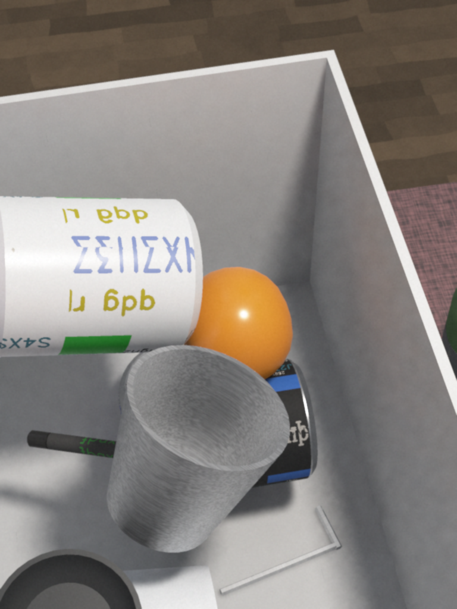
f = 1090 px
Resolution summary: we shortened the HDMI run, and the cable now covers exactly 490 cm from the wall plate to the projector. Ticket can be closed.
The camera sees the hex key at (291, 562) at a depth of 68.1 cm.
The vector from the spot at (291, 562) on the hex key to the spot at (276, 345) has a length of 15.7 cm.
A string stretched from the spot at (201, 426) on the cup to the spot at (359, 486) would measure 17 cm.
